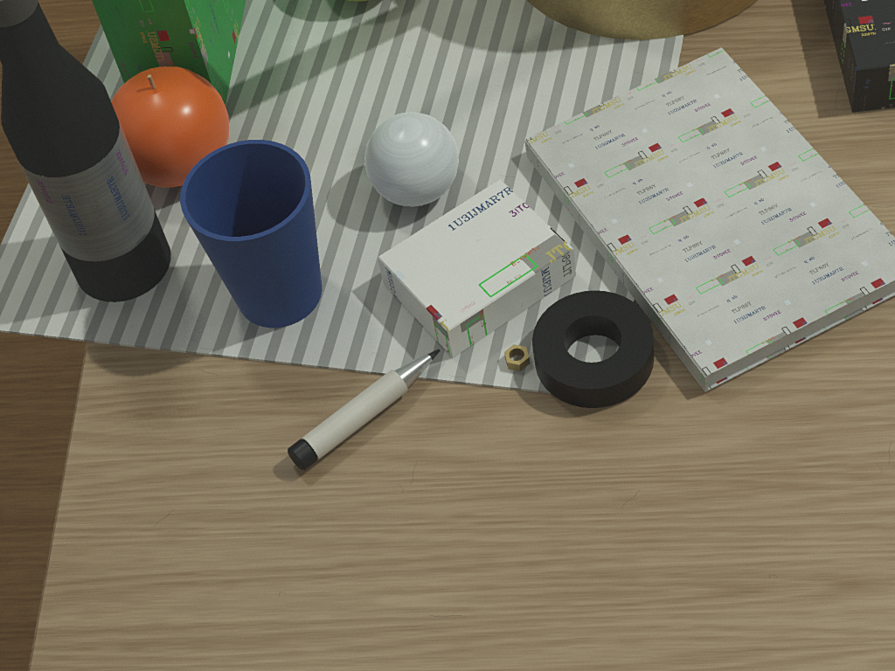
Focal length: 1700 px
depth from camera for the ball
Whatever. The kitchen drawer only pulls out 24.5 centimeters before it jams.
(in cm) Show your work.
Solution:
Real size ≈ 5.6 cm
Endpoints: (364, 159), (458, 159)
Size in pixels = 458 − 364 = 94 px
Distance from the camera = focal length × real size / size in pixels = 1700 × 5.6 / 94 = 101.3 cm
